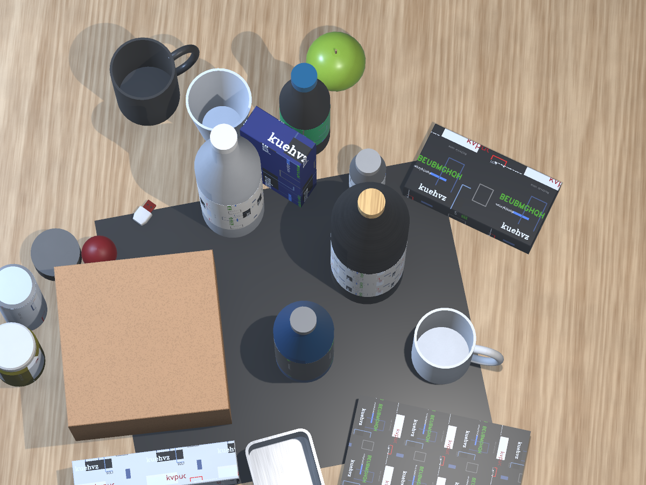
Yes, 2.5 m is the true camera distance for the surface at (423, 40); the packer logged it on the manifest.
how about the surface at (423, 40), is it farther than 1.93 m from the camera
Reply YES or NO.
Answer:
YES
